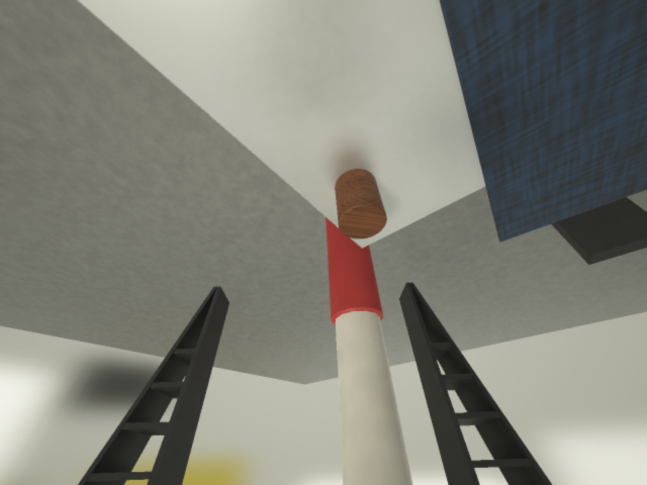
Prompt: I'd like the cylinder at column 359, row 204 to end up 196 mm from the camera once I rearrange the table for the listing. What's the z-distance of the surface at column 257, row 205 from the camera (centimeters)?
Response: 139.8

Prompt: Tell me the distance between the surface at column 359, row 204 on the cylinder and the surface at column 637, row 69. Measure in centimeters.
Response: 20.1

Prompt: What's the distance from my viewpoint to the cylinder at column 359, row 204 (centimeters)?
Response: 17.7

